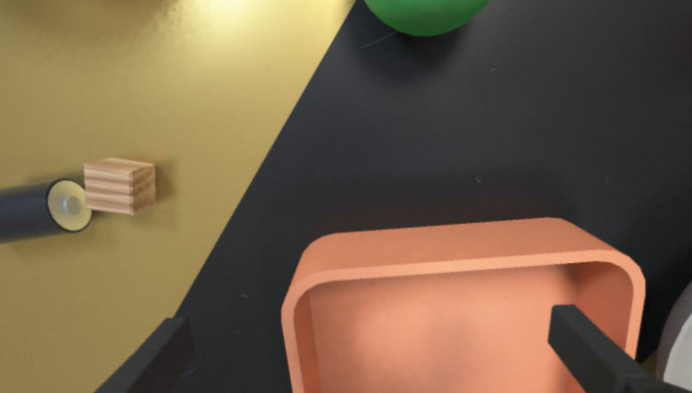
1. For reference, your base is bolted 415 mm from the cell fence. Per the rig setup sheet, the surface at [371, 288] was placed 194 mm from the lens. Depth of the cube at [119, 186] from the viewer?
168 mm
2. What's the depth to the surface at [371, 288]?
194 mm
